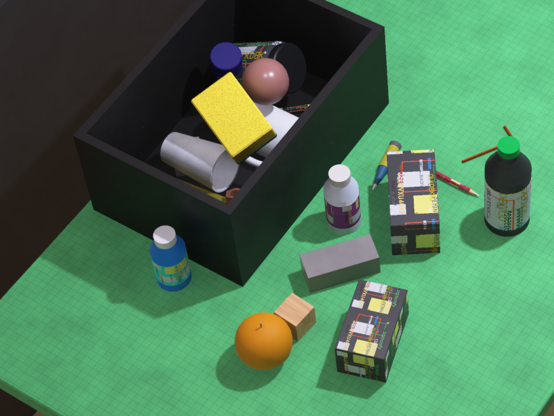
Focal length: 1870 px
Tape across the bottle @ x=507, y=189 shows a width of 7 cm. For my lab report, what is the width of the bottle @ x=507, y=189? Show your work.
Actual size = 7.0 cm (from the question)
No estimate is needed, so the answer is 7.0 cm.
